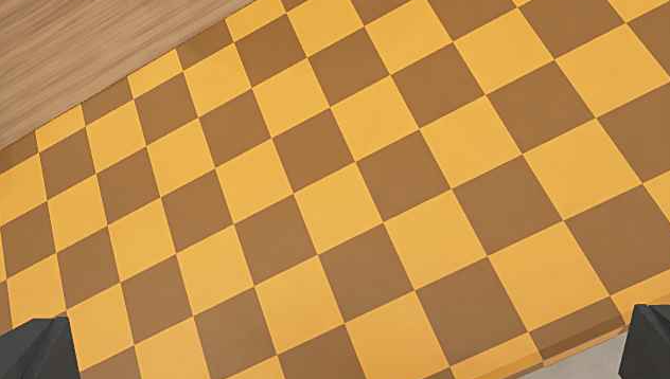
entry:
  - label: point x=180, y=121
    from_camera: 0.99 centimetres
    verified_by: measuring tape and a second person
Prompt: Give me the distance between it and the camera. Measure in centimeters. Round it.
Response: About 19 centimetres, going by the photo. Is 0.99 centimetres a typo?

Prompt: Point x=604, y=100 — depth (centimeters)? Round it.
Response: 15 centimetres

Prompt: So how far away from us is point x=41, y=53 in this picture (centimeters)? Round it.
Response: 22 centimetres

